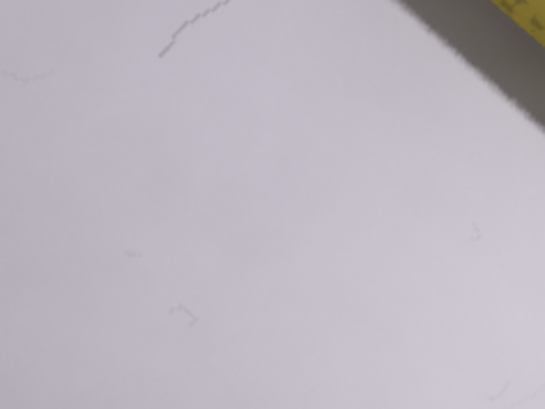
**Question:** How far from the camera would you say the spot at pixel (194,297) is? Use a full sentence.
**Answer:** The spot at pixel (194,297) sits 0.221 m from the camera.

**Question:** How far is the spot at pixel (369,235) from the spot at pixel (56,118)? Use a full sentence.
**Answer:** Between the spot at pixel (369,235) and the spot at pixel (56,118), the distance is 0.068 m.

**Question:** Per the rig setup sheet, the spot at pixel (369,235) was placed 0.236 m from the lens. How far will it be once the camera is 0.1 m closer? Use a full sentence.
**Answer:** That comes to 0.136 m.

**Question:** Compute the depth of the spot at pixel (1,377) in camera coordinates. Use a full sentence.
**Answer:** The depth at the spot at pixel (1,377) is 0.205 m.

